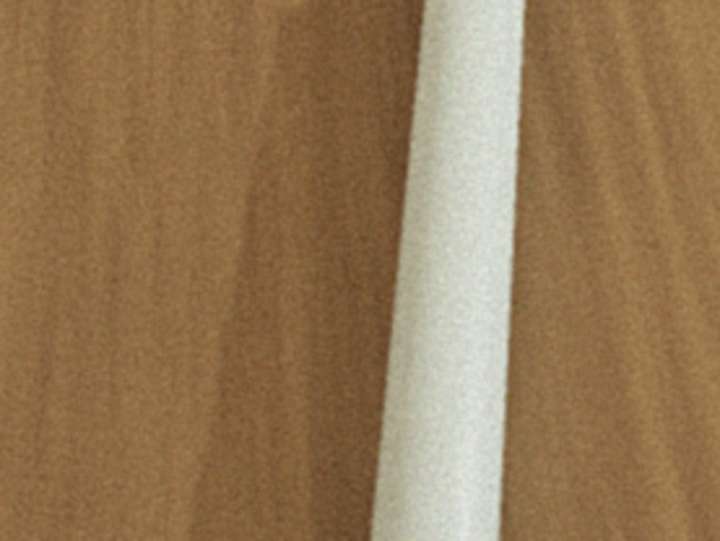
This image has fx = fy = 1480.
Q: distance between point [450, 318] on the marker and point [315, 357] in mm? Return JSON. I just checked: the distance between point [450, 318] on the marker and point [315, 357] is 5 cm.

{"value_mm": 50}

